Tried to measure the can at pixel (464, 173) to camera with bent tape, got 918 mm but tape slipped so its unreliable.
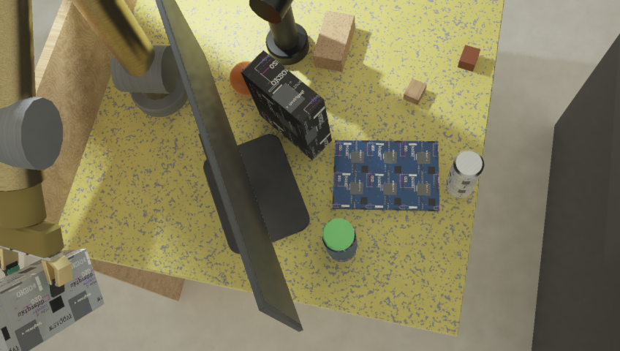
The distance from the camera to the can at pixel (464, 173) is 1021 mm.
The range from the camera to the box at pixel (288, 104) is 1034 mm.
